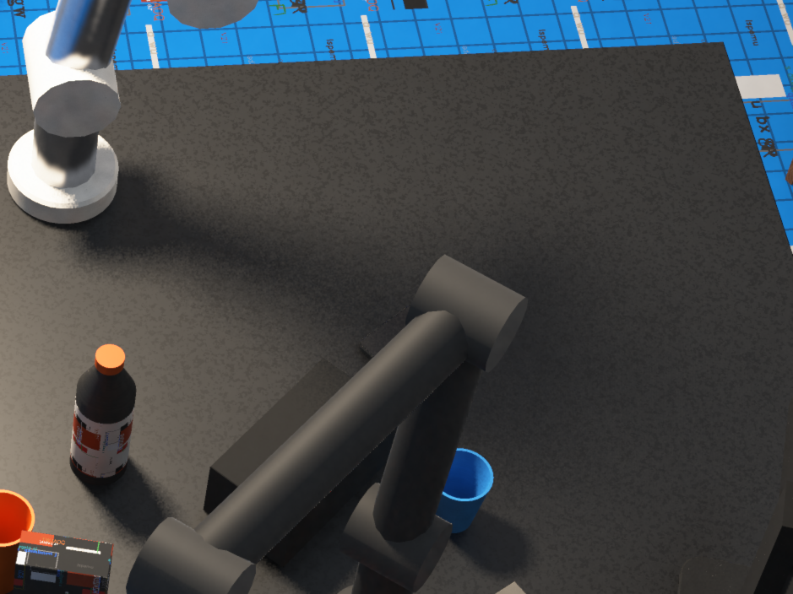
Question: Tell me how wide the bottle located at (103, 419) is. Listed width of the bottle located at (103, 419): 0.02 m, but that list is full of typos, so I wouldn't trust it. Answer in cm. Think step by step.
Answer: Depth ≈ 324.3 cm
Opposite edges: (74, 411), (132, 418)
Apparent span = √((132 - 74)² + (418 - 411)²) = 58 px
Focal length ≈ 3130 px
Real span = depth · apparent span / focal length = 324.3 · 58 / 3130 = 6.0 cm
